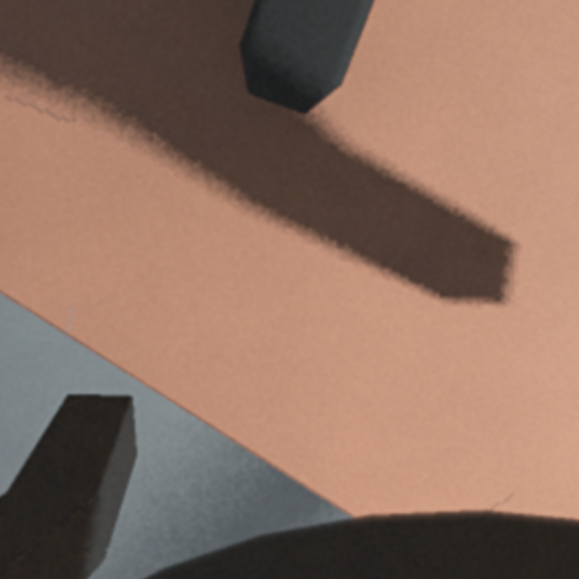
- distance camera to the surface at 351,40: 132 millimetres
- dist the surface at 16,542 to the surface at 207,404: 63 millimetres
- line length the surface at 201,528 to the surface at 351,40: 1159 millimetres
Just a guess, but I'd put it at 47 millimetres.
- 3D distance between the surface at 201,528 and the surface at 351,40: 1159 millimetres
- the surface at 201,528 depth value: 1239 millimetres
